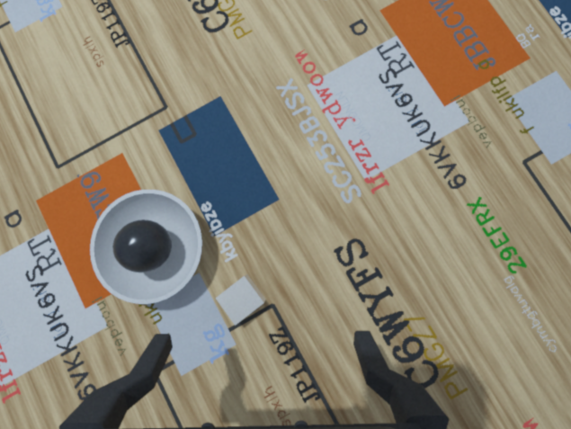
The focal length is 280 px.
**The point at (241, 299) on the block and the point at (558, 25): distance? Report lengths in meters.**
about 0.355 meters

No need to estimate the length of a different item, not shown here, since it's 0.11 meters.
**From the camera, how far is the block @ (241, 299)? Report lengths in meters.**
about 0.217 meters

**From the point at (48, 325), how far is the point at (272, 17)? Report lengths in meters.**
about 0.327 meters

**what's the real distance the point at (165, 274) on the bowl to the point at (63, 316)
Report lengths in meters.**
about 0.094 meters

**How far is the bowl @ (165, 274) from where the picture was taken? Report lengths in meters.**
about 0.23 meters

